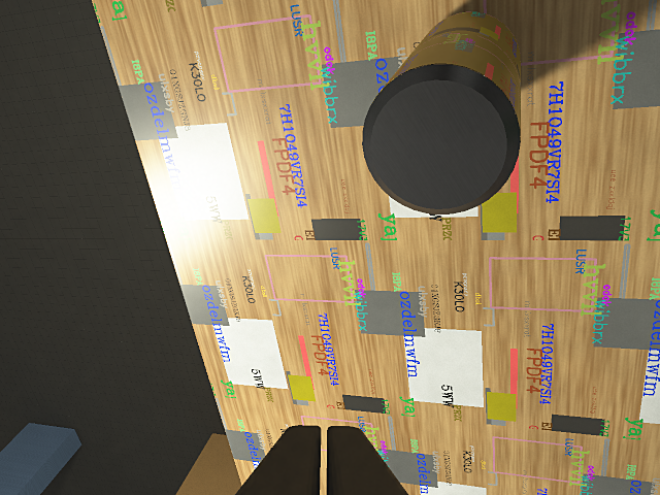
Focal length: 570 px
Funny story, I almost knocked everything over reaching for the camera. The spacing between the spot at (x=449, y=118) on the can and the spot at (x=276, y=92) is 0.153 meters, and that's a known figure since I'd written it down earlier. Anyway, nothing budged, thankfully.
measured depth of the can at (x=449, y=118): 0.159 meters
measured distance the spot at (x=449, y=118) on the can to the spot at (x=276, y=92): 0.153 meters
